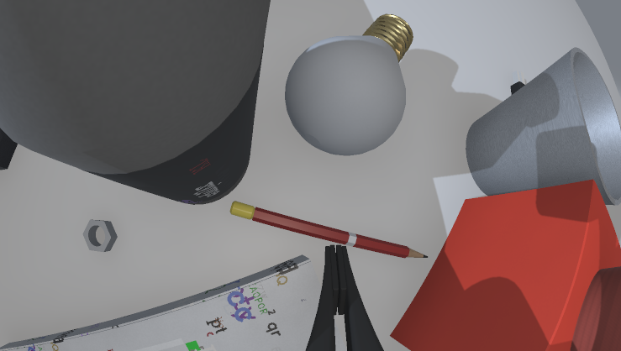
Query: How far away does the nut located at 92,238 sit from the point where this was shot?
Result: Approx. 4.6 in
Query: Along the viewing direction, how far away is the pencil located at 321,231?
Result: Approx. 5.6 in
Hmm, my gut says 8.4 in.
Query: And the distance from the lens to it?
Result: Approx. 5.6 in
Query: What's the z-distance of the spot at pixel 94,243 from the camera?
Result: Approx. 4.5 in
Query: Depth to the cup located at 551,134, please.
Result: Approx. 4.1 in
